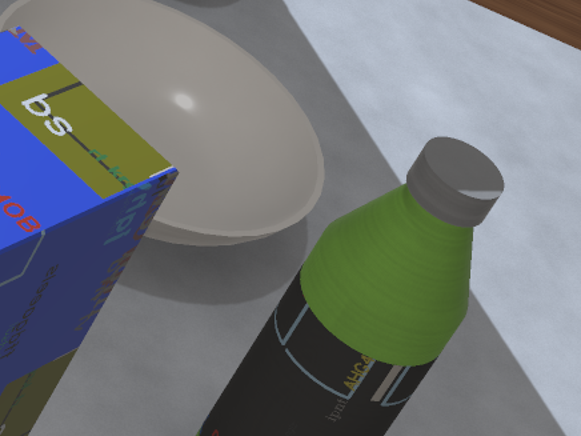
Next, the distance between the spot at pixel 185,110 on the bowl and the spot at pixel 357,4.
about 18 centimeters
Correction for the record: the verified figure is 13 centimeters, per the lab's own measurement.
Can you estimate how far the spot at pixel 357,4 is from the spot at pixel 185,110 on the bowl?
13 centimeters
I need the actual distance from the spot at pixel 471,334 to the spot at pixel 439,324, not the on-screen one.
about 16 centimeters
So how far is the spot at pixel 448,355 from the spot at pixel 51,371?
about 29 centimeters
